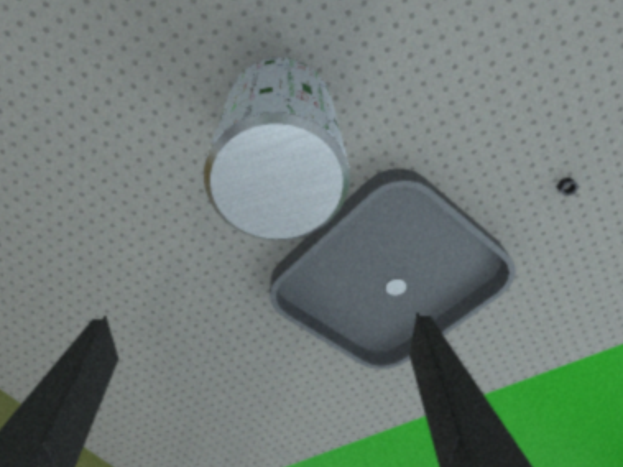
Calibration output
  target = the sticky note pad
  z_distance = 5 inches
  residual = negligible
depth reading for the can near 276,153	8.4 inches
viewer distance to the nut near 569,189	14.2 inches
